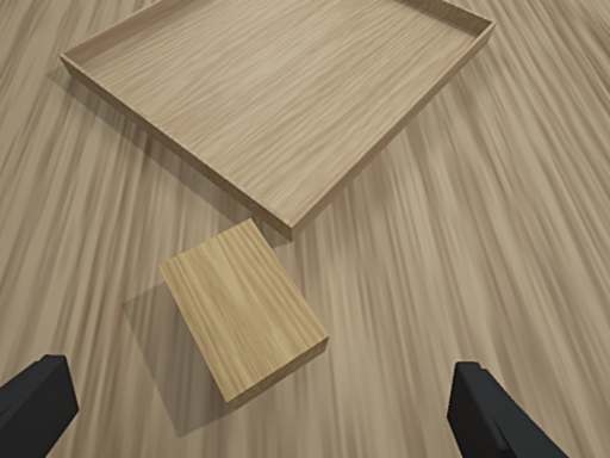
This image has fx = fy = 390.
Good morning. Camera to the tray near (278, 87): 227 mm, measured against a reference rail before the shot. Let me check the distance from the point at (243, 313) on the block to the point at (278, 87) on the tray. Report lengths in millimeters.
Approximately 142 mm.
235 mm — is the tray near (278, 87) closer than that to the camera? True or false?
True.
